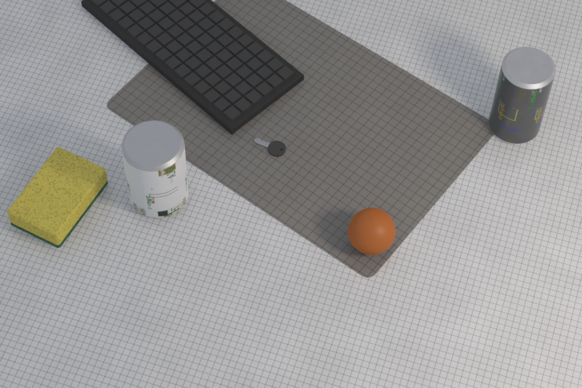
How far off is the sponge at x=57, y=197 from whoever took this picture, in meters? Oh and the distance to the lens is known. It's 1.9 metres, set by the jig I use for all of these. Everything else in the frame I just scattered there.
1.9 metres

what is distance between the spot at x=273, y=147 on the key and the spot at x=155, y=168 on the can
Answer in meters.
0.24 metres

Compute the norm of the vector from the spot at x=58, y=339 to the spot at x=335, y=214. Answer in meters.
0.43 metres

